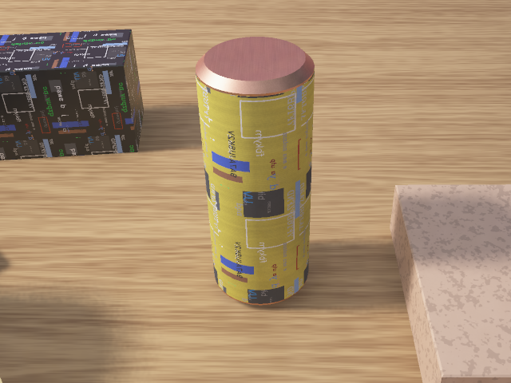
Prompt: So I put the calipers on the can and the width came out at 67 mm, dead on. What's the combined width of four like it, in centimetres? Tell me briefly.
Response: That comes to 26.8 centimeters.

